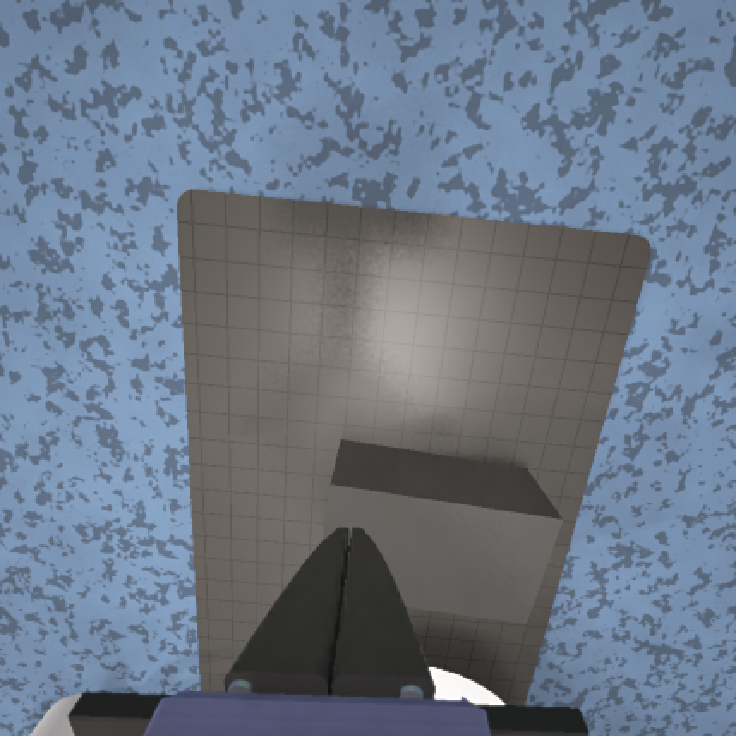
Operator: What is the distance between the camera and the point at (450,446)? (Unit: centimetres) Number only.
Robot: 23
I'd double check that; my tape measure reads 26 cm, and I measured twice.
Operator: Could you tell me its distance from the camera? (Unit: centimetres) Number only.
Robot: 26
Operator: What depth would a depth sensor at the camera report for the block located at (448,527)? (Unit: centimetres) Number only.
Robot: 20.9
